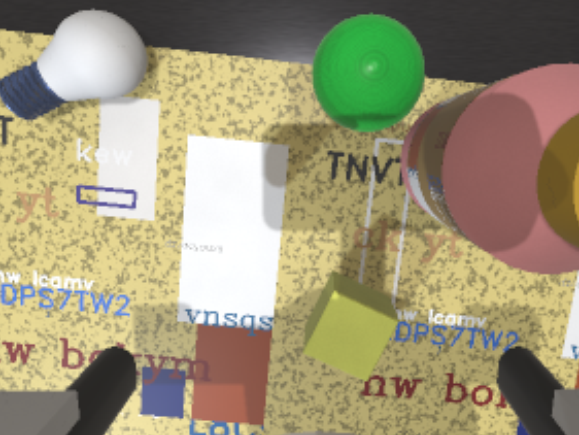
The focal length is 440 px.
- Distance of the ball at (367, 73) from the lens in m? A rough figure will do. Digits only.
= 0.13
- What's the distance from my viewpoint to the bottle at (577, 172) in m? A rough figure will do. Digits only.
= 0.07
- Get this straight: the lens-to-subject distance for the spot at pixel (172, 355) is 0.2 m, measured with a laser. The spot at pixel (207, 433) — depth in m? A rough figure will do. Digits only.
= 0.21
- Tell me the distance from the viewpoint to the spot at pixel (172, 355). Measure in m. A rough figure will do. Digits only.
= 0.2
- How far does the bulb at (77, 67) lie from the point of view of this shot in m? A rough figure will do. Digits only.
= 0.15
